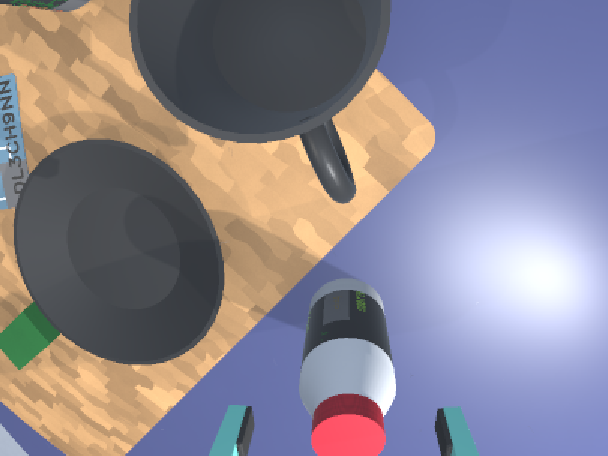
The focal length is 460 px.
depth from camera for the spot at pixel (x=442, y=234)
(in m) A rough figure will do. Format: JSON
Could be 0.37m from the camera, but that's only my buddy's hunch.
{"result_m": 0.25}
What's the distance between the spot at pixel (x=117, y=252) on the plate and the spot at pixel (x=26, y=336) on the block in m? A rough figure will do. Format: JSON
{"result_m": 0.11}
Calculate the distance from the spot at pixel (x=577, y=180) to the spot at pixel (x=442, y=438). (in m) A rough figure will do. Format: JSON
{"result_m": 0.18}
